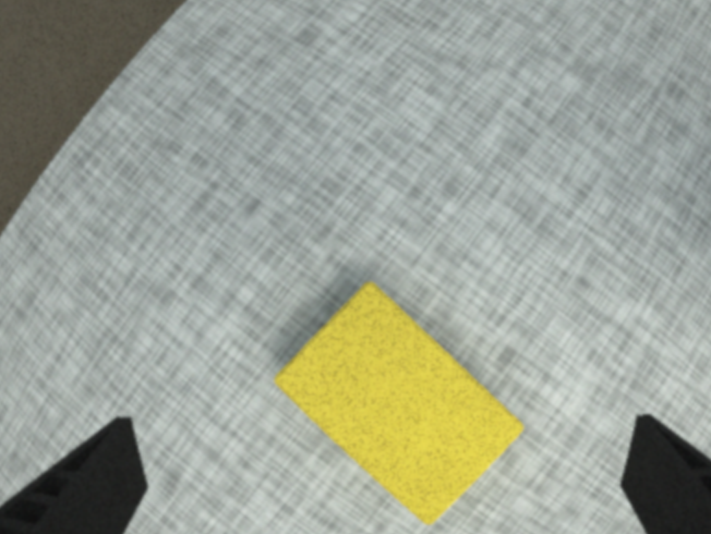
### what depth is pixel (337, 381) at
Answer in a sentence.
The camera is separated from pixel (337, 381) by 26.2 centimetres.

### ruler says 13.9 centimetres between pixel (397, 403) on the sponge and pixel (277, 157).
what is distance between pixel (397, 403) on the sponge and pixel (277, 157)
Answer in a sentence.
The straight-line distance between pixel (397, 403) on the sponge and pixel (277, 157) is 13.9 centimetres.

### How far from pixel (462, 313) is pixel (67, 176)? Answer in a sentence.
Between pixel (67, 176) and pixel (462, 313), the distance is 23.4 centimetres.

